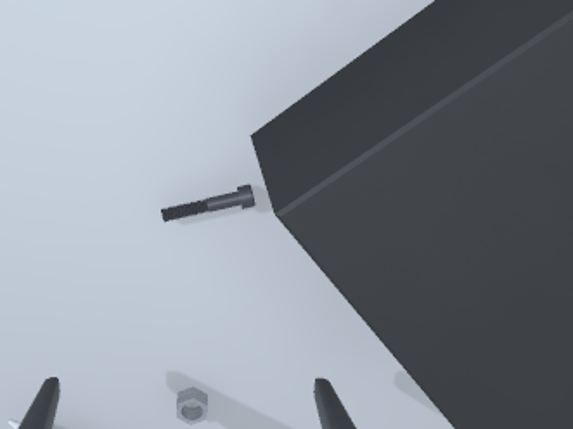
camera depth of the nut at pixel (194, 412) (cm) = 19.2
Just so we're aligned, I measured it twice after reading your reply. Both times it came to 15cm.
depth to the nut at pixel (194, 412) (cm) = 15
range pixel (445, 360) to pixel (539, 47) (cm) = 5.2
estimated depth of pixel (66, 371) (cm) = 14.1
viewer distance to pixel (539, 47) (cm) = 8.3
